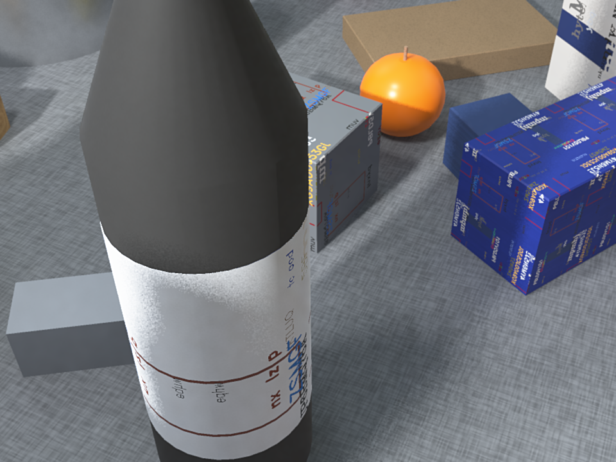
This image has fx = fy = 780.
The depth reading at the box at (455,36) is 64.7 centimetres.
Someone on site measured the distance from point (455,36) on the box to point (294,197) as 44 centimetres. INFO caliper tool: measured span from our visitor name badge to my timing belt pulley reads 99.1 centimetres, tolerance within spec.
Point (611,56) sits 54.9 centimetres from the camera.
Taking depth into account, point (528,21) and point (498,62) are 6.1 centimetres apart.
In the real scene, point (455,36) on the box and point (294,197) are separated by 44 centimetres, point to point.
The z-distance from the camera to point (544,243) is 43.3 centimetres.
